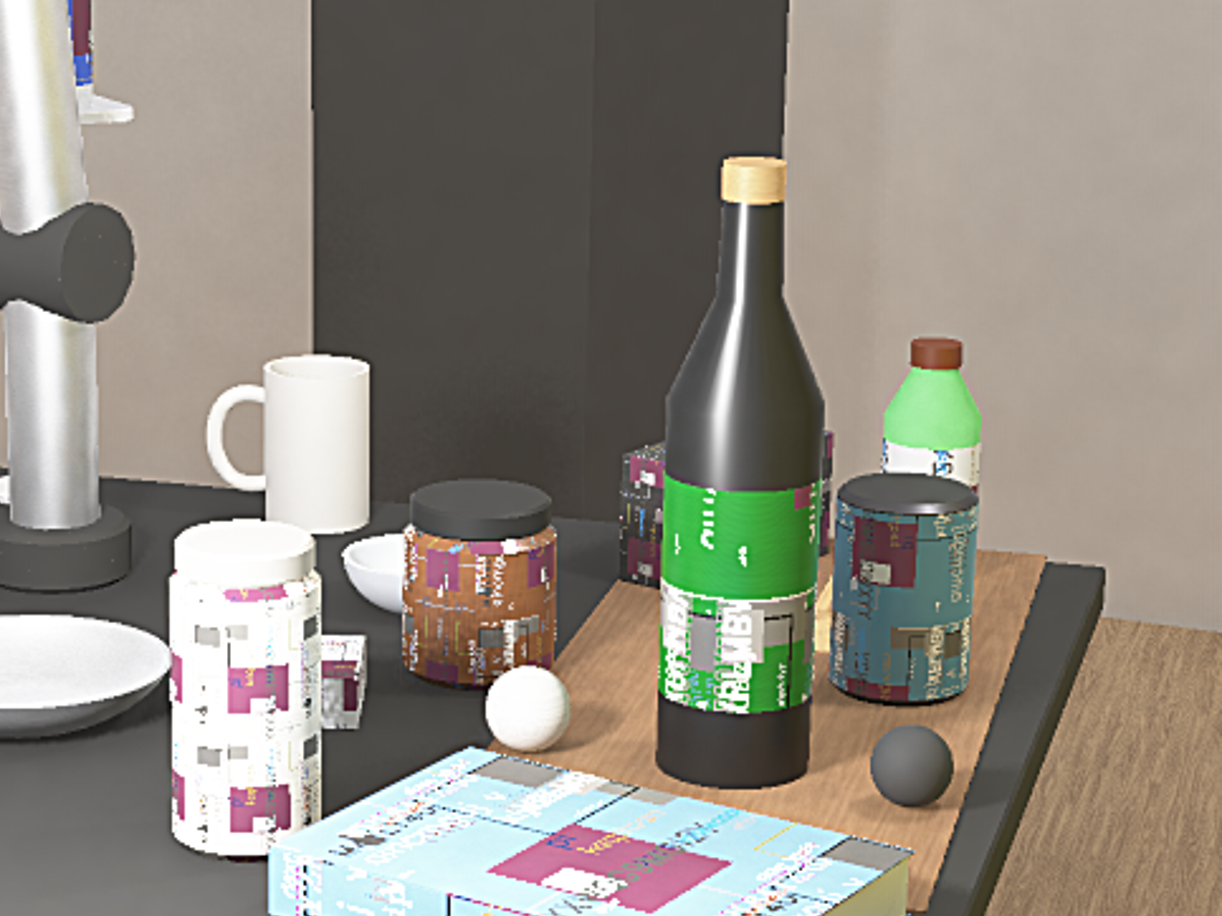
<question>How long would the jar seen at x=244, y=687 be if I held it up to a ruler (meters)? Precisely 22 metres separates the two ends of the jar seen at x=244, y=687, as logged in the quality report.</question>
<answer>It looks closer to 0.15 metres, so I'd double-check that 22 metres.</answer>
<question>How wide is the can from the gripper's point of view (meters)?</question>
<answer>0.07 metres</answer>
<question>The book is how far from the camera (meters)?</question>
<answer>1.39 metres</answer>
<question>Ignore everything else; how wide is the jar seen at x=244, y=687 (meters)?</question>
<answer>0.07 metres</answer>
